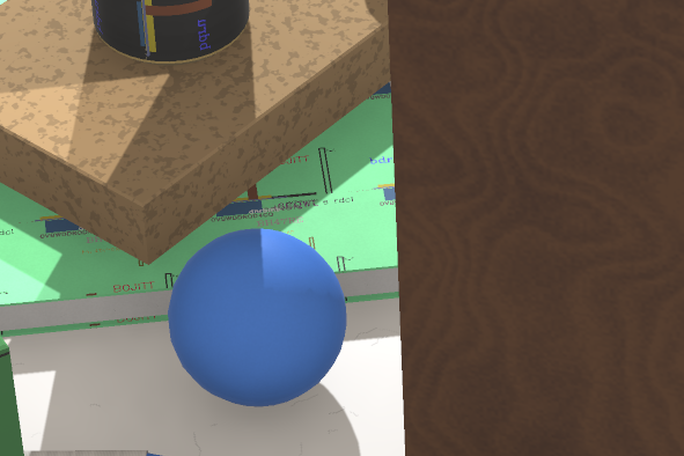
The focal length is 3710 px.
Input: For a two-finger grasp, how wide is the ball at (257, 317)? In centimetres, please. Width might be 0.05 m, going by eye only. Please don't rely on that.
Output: Roughly 5.6 cm
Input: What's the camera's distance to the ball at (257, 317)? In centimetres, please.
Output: Roughly 115.6 cm
